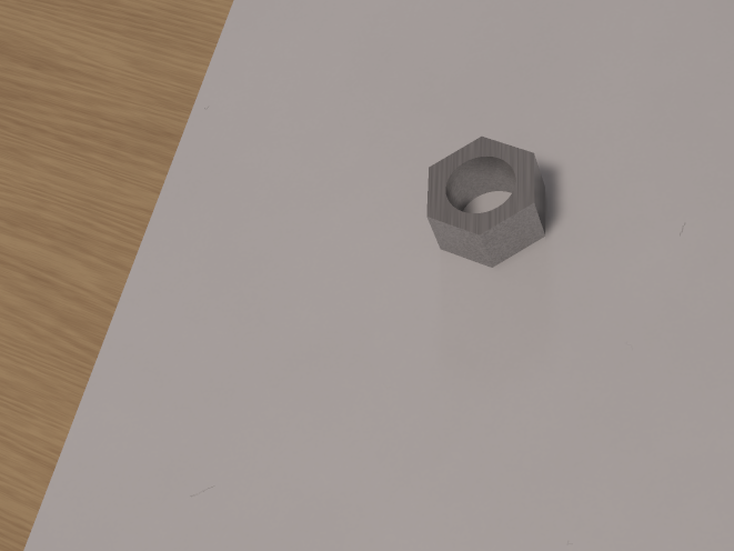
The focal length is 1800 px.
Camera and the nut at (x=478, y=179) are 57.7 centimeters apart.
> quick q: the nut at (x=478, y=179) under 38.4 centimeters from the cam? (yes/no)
No.
